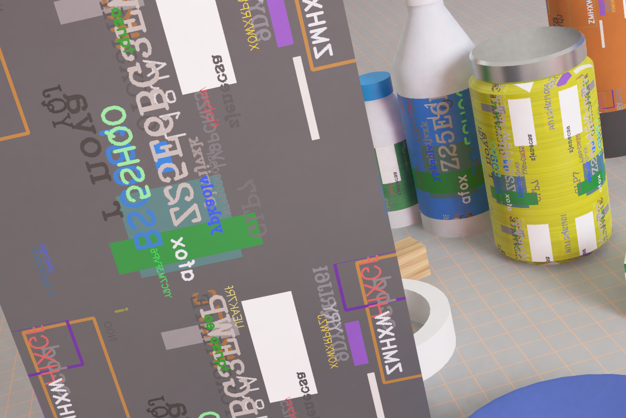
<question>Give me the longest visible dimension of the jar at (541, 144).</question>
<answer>0.161 meters</answer>
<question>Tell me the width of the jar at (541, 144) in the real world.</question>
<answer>0.08 meters</answer>
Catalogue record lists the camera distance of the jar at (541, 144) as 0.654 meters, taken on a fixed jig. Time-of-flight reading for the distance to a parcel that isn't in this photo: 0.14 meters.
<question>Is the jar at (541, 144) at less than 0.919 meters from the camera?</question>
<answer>yes</answer>
